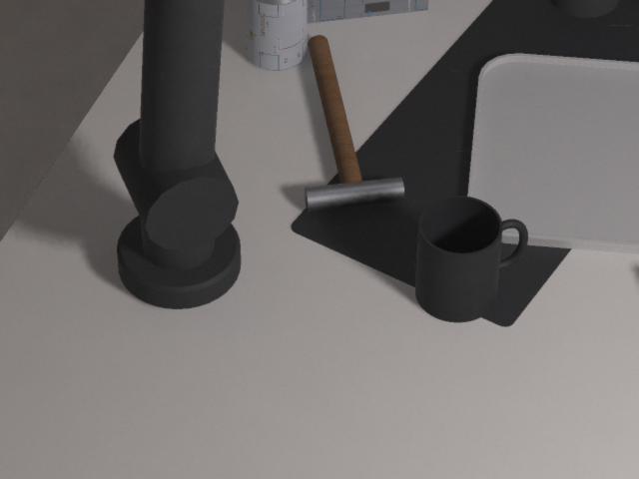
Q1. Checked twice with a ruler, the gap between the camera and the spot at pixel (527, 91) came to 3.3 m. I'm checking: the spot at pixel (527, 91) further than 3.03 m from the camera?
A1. yes

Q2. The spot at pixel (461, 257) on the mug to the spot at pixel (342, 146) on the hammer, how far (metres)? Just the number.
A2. 0.32

